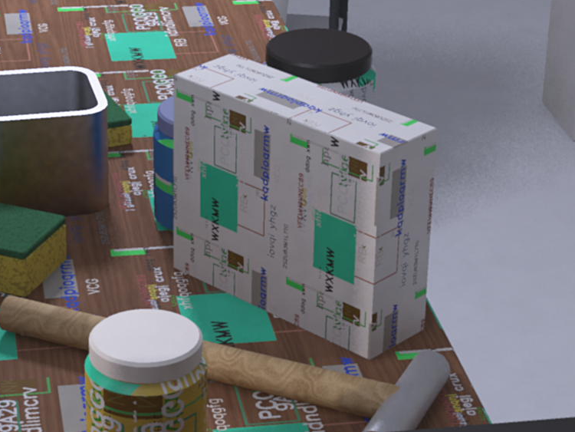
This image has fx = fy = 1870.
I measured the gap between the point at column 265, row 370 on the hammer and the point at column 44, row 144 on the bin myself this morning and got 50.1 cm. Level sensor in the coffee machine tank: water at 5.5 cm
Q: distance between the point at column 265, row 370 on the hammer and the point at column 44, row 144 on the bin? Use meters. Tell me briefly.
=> 0.501 m, going by the figure you gave.
